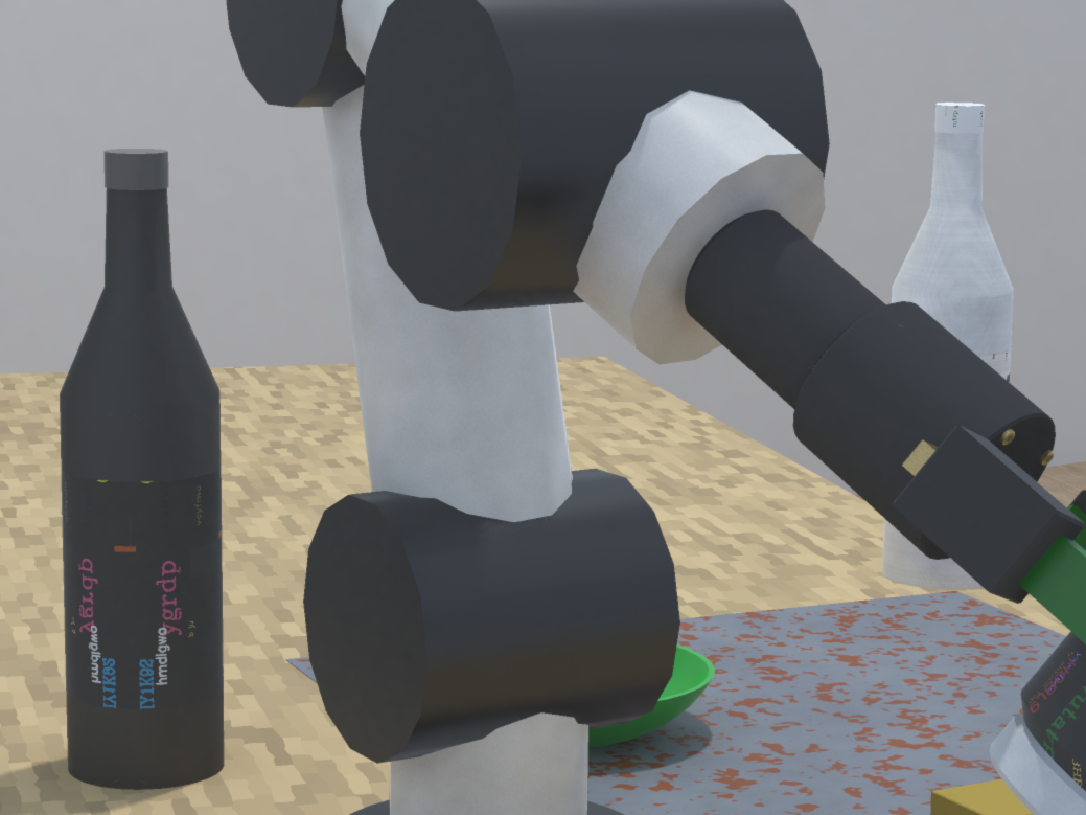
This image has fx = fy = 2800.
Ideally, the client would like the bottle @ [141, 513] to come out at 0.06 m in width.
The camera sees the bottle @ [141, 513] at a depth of 1.31 m.
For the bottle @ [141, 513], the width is 0.08 m.
